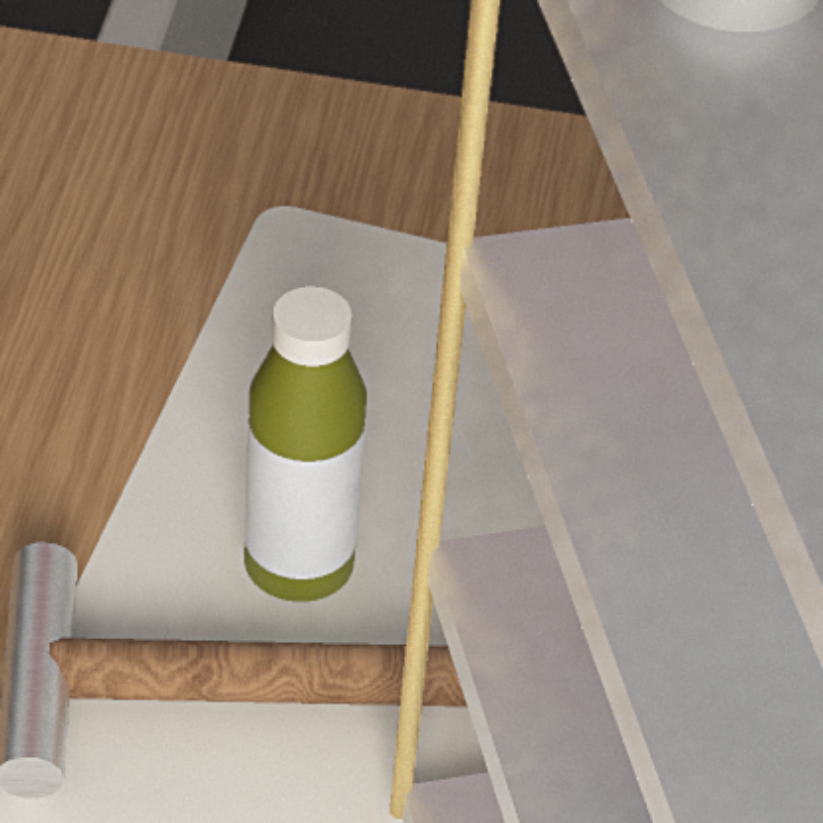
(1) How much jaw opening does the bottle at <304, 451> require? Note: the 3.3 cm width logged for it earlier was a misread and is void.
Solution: 4.5 cm
